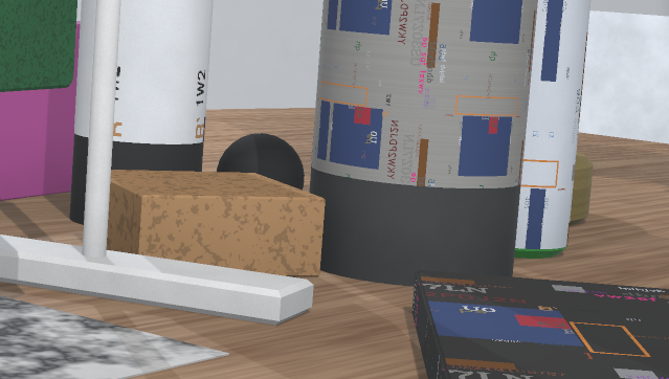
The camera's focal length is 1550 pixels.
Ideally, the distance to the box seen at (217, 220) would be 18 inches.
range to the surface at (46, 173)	30.9 inches
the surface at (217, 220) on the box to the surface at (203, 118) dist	5 inches
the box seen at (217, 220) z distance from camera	23.4 inches
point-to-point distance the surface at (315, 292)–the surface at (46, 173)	9.7 inches
